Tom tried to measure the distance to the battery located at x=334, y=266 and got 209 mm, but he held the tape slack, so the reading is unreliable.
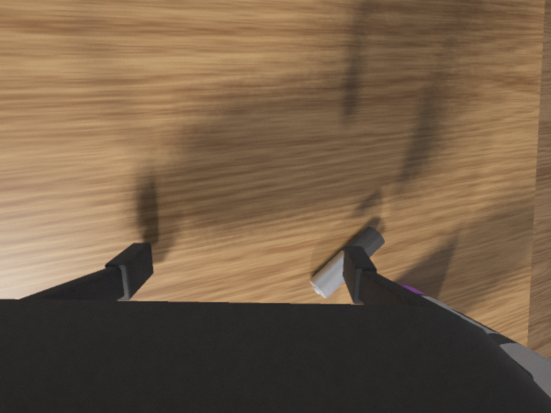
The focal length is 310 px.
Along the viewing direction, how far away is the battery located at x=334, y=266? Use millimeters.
180
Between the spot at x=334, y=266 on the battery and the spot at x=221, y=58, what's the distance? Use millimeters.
127
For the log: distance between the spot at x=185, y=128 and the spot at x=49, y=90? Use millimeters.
56
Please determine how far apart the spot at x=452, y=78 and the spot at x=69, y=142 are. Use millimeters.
224
